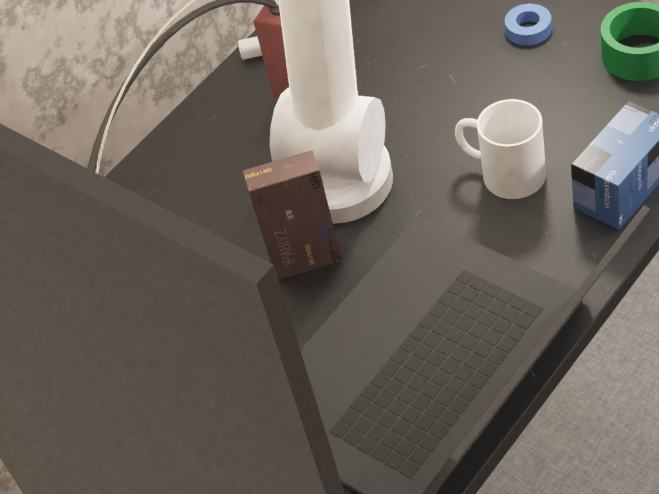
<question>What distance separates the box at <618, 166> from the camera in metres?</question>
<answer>About 1.695 meters.</answer>
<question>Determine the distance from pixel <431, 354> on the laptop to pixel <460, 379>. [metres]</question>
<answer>About 0.048 meters.</answer>
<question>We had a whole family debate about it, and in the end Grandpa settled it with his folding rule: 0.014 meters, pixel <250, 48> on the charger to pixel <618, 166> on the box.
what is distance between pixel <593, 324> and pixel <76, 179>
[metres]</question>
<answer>About 0.746 meters.</answer>
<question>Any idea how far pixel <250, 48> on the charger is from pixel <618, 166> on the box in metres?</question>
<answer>About 0.582 meters, going by the photo. Is 0.014 meters a typo?</answer>
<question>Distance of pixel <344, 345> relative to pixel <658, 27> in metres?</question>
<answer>About 0.624 meters.</answer>
